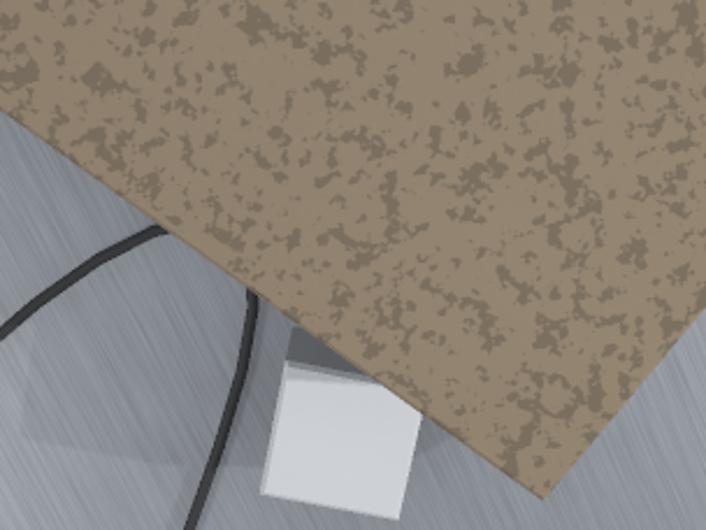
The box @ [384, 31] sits 18.2 cm from the camera.
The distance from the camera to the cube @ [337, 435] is 26.2 cm.
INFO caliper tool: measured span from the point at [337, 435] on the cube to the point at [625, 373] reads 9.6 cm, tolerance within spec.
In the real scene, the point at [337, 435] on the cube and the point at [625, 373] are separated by 9.6 cm, point to point.
